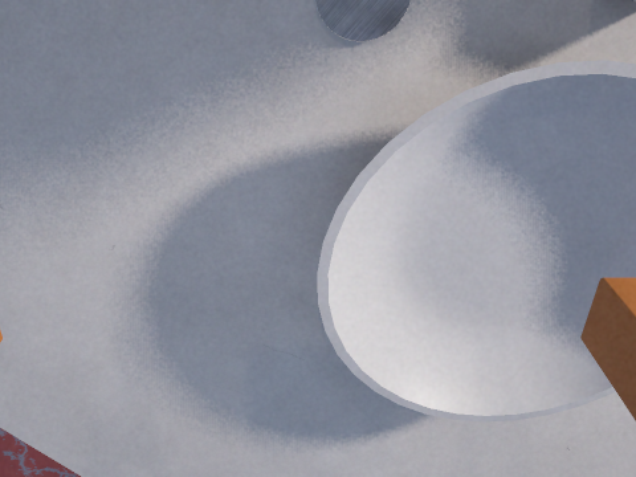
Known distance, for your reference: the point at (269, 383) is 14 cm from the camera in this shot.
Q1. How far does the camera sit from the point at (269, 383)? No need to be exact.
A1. 14 cm

